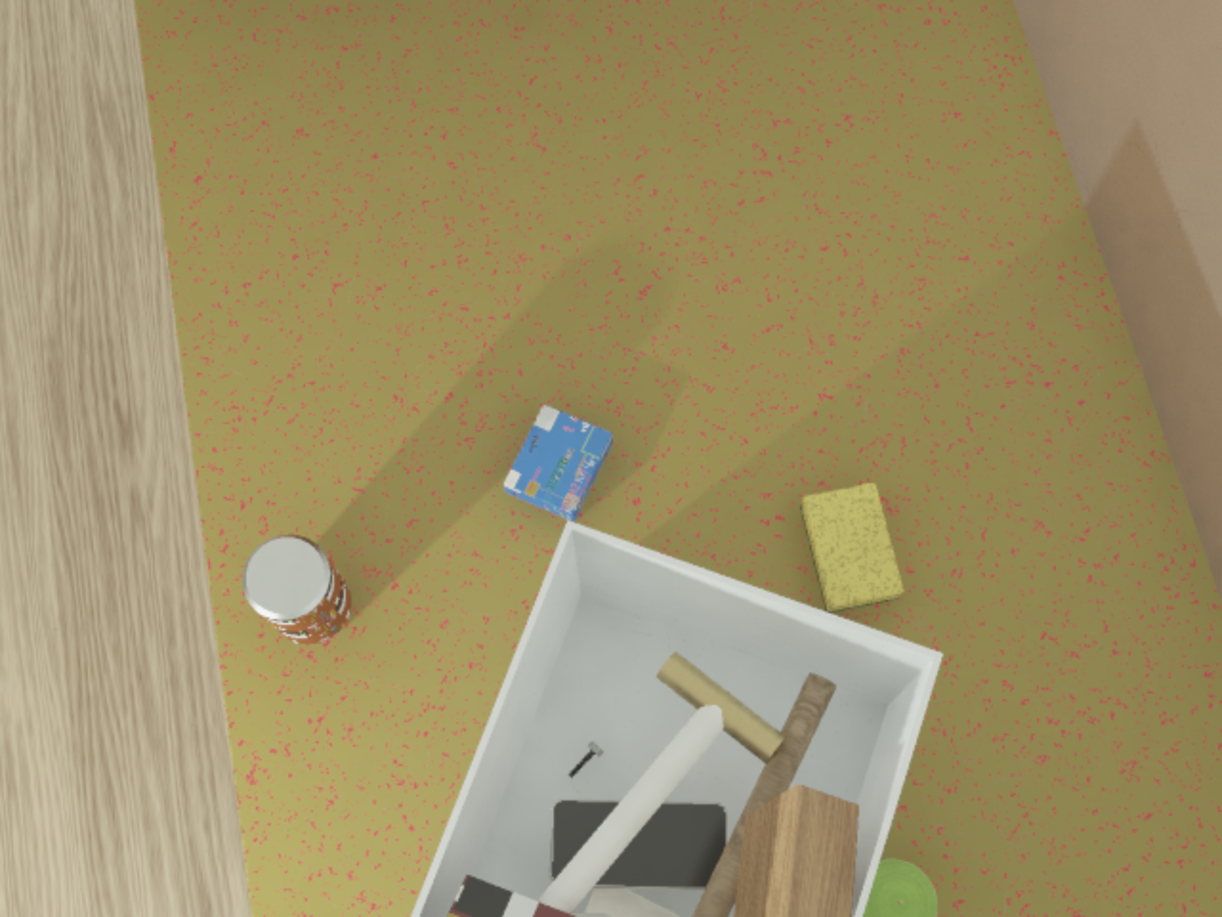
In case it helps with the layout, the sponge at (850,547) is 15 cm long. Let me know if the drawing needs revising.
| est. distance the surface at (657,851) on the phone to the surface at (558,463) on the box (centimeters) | 50 |
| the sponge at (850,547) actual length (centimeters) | 15 |
